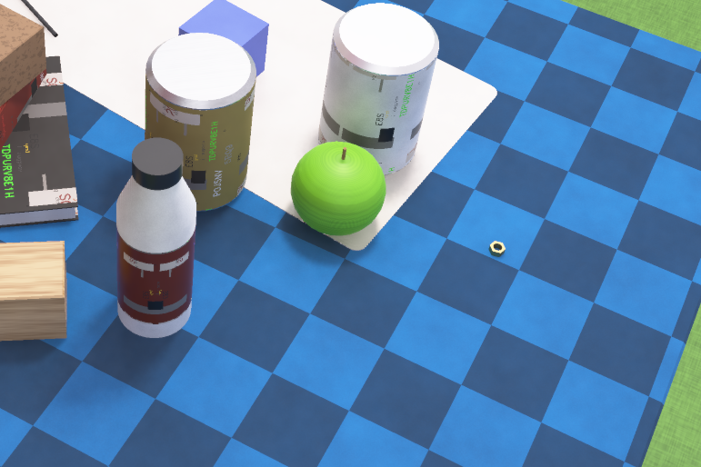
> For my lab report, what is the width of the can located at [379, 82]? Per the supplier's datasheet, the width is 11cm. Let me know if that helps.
11cm
